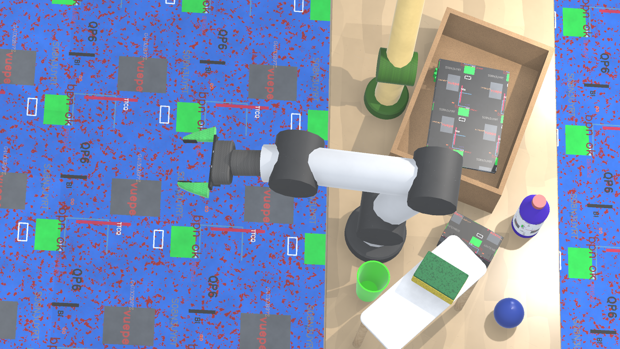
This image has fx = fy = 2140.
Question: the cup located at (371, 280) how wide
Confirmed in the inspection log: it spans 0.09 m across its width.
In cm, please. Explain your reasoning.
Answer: Physical span ≈ 9.0 cm (as stated)
No estimate is needed, so the answer is 9.0 cm.
